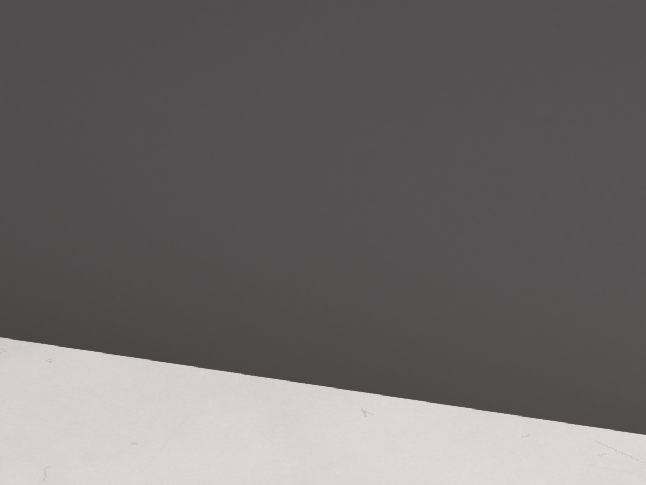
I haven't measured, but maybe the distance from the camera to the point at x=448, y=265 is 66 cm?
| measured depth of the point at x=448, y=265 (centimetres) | 37.1 |
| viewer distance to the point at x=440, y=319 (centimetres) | 37.9 |
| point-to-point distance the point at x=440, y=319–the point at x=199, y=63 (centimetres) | 8.2 |
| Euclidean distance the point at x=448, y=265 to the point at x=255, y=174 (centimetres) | 4.9 |
